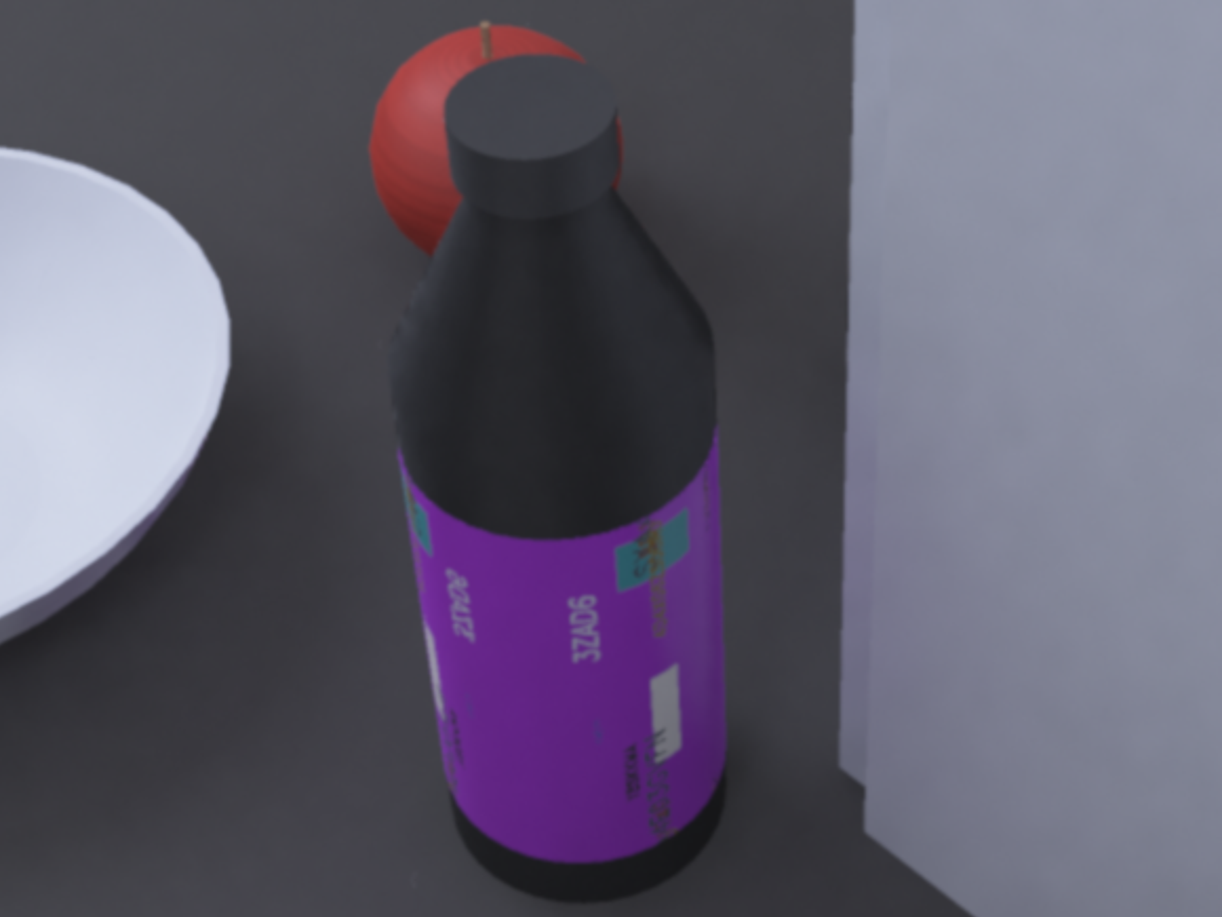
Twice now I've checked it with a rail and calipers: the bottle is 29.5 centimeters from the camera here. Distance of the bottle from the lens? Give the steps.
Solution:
Distance from the camera = 29.5 cm, as given
So the depth is 29.5 cm.
